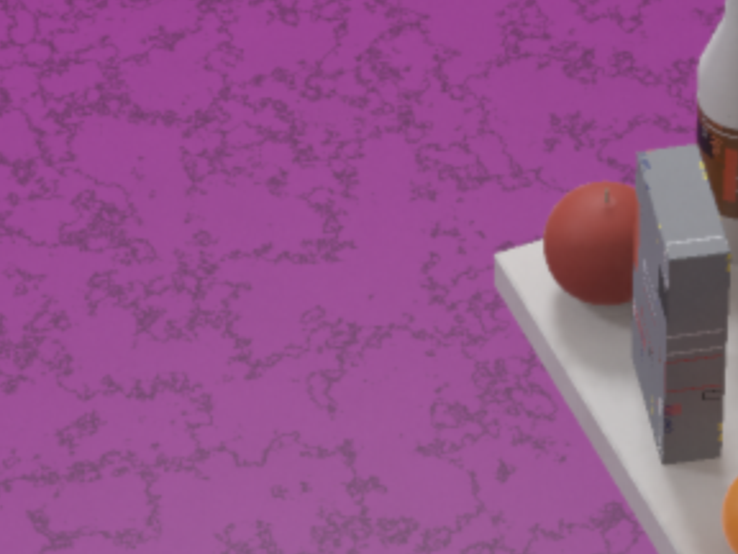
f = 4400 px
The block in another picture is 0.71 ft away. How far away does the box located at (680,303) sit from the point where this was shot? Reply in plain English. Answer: It's roughly 8.3 ft from the lens.
